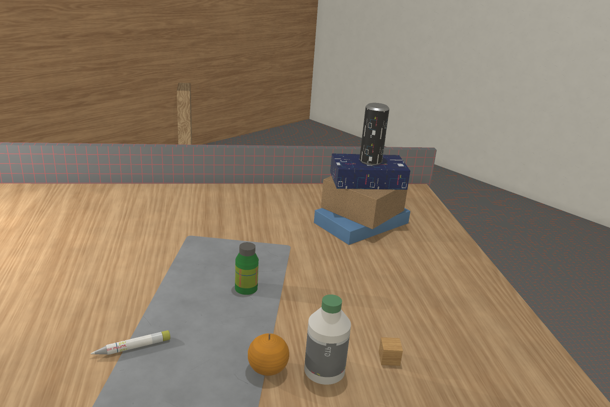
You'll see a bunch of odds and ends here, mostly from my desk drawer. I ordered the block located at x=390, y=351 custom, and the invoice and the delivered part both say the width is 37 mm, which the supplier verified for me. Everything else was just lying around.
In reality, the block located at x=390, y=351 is 37 mm wide.
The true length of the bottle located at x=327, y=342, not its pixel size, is 143 mm.
